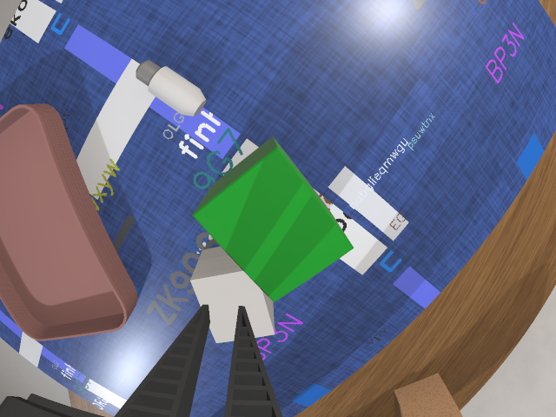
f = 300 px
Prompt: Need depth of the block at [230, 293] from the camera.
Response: 16.8cm.

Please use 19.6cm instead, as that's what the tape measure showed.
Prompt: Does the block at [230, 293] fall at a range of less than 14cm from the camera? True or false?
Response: False

